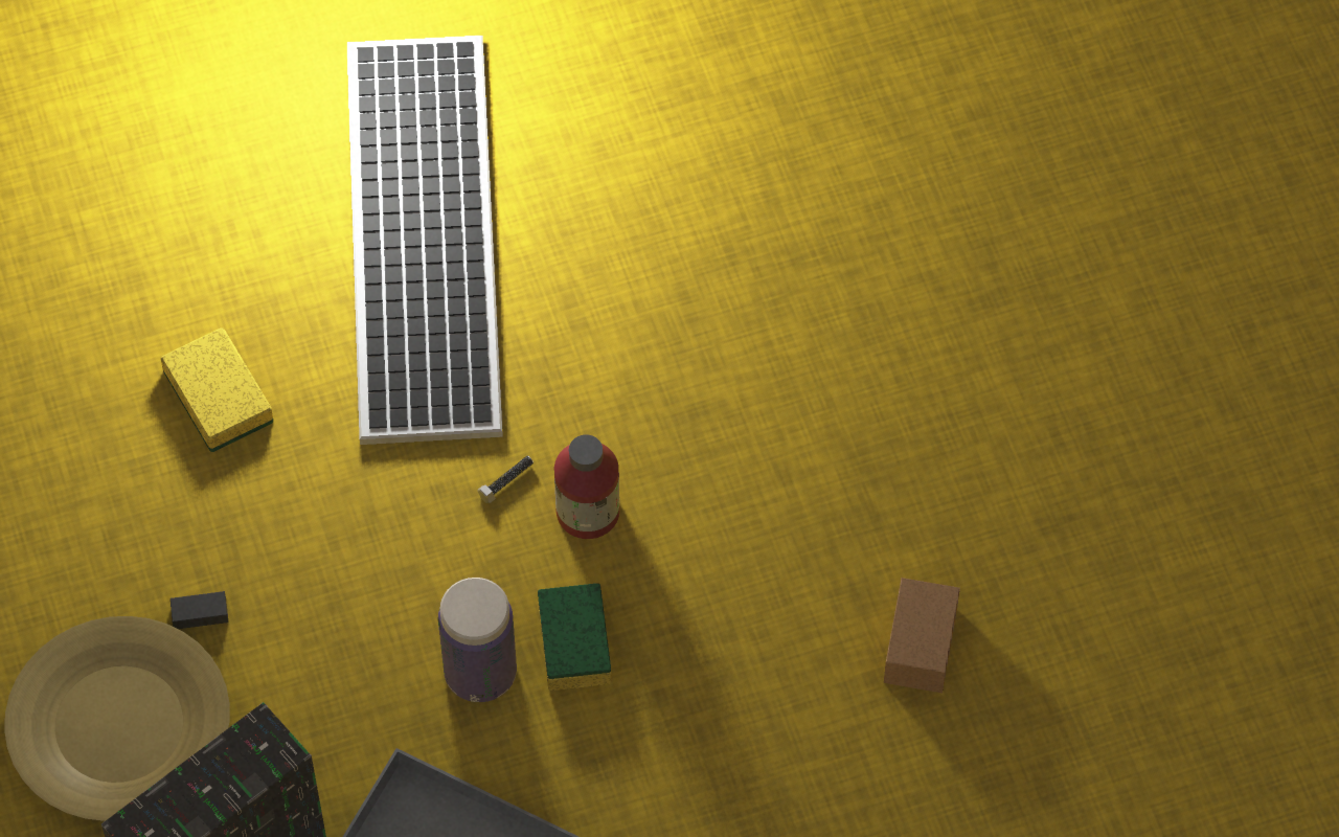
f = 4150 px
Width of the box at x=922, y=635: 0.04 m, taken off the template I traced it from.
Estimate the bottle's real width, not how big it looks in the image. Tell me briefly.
0.04 m wide.
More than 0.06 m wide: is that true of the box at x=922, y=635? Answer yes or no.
No.
